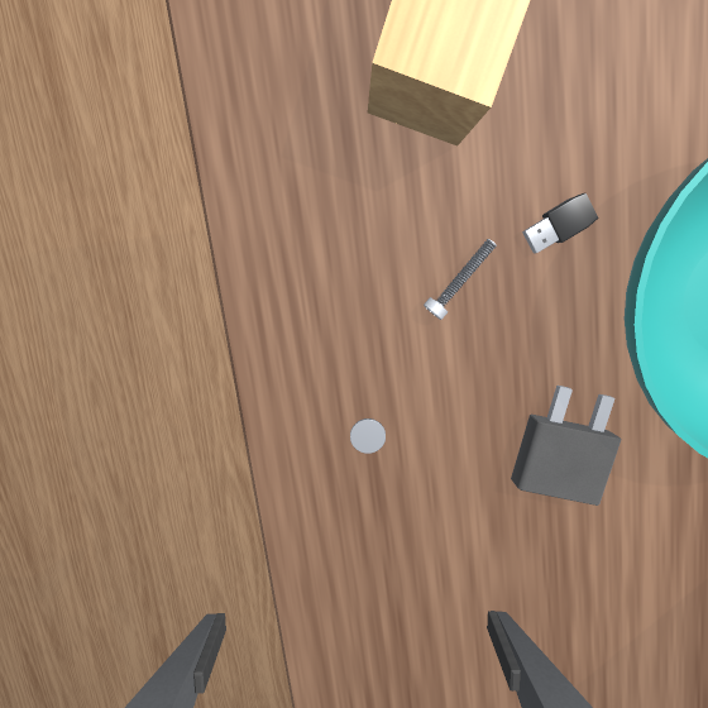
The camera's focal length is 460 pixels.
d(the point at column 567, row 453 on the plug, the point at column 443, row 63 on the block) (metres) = 0.181
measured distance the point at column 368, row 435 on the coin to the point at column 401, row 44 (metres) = 0.17
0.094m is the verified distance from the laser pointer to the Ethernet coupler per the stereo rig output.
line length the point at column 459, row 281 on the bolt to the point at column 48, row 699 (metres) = 1.312
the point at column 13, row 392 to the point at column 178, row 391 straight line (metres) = 0.312
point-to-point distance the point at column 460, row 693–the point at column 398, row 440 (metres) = 0.162
